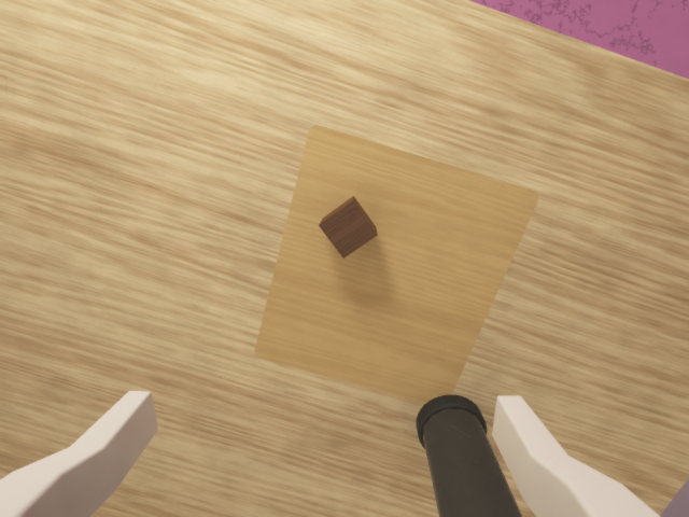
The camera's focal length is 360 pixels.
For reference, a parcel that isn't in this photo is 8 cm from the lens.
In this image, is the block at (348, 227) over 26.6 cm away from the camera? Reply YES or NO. YES
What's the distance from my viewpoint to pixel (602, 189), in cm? 40
